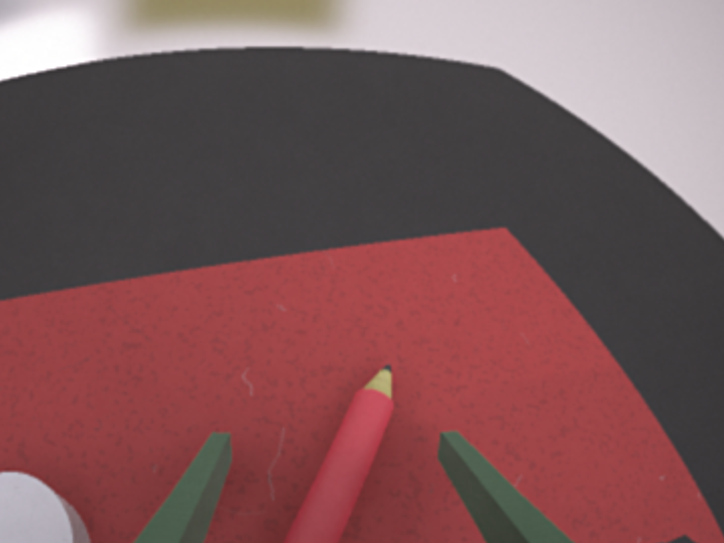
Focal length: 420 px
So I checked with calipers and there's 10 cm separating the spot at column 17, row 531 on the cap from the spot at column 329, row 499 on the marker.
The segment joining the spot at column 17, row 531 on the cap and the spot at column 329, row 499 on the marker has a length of 10 cm.
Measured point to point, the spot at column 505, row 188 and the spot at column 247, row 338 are 248 cm apart.
